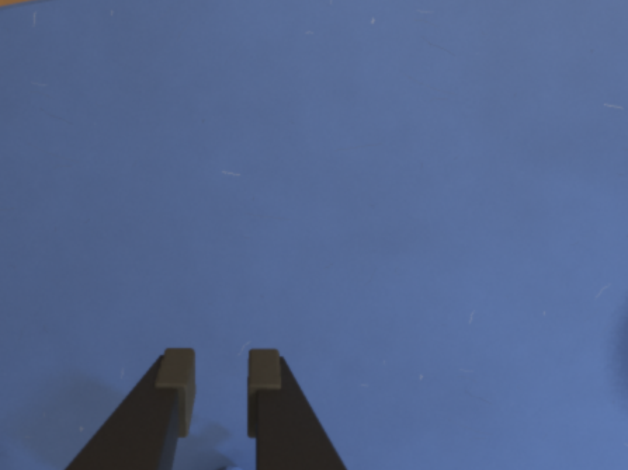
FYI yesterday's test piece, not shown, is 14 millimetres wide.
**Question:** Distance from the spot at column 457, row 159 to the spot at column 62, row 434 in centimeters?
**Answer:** 23.7 centimetres.

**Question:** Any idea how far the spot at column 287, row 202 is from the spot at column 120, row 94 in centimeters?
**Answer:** 9 centimetres.

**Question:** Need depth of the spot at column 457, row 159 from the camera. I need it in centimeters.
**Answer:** 31 centimetres.

